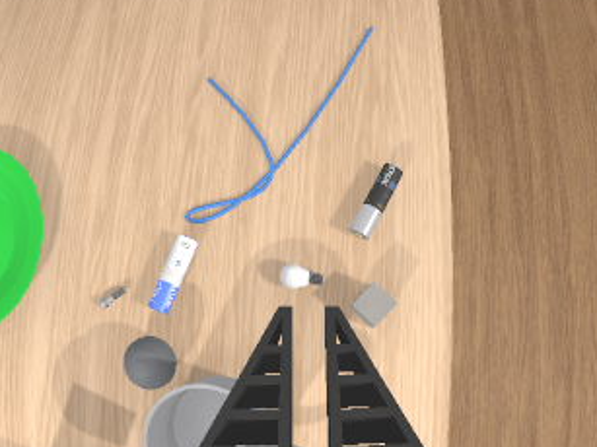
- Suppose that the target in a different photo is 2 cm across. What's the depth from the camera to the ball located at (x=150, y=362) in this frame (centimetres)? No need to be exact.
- The ball located at (x=150, y=362) sits 36 cm from the camera.
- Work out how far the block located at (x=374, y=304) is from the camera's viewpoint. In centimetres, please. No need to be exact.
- The block located at (x=374, y=304) has a depth from the camera of 39 cm.
